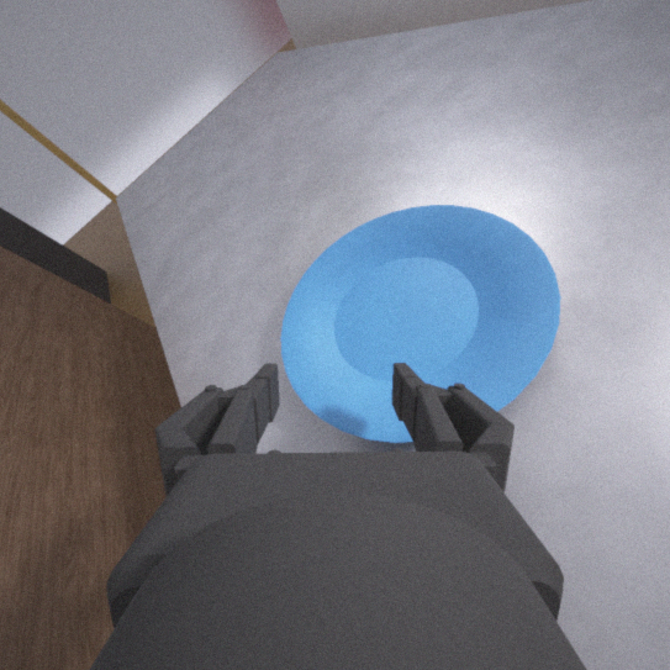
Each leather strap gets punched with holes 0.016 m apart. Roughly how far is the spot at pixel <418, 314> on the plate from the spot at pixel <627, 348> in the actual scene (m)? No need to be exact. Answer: Approximately 0.12 m
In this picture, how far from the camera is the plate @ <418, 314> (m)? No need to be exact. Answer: Approximately 0.22 m
